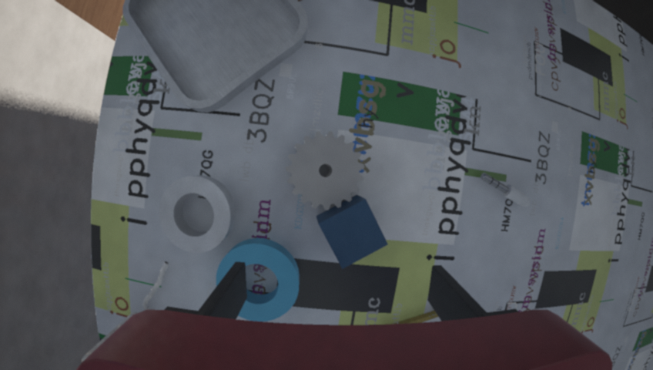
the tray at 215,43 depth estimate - 23 cm
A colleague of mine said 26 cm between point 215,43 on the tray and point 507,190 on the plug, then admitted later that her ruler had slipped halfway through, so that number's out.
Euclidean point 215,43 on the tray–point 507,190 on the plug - 27 cm
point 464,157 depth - 25 cm
